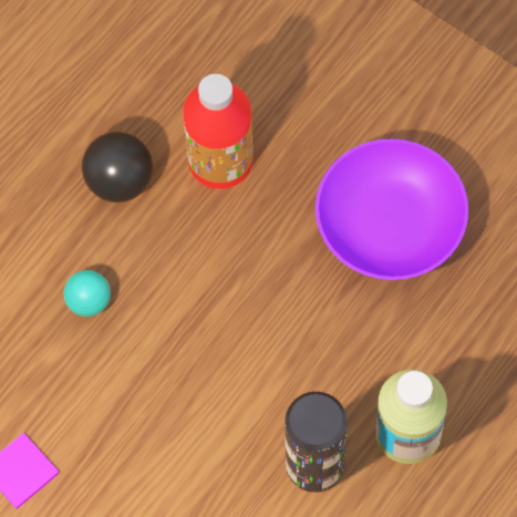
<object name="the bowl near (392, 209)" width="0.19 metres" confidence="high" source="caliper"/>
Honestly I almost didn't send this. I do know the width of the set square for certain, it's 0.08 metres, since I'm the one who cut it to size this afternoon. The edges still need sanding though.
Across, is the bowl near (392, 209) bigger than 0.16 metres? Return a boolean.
true
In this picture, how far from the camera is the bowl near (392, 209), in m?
2.97 metres.
